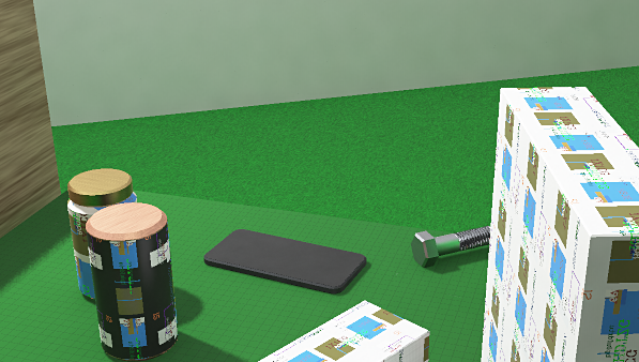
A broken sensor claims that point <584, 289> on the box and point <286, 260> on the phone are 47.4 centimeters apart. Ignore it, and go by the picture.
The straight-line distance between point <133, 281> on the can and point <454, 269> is 33.4 centimeters.
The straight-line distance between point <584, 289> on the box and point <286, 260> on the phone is 55.8 centimeters.
